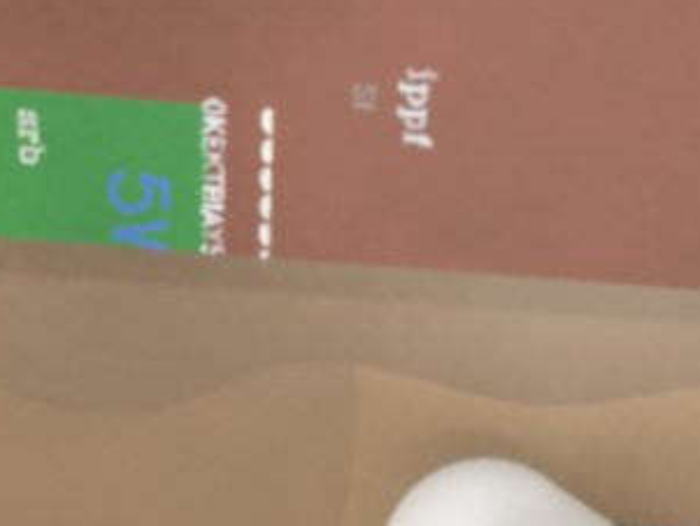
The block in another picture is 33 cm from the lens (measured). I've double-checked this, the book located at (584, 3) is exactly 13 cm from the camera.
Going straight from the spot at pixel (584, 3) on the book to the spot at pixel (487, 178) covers 2.9 cm.
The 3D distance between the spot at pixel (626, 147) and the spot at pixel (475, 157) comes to 2.2 cm.
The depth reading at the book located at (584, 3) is 13 cm.
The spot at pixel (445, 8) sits 13.3 cm from the camera.
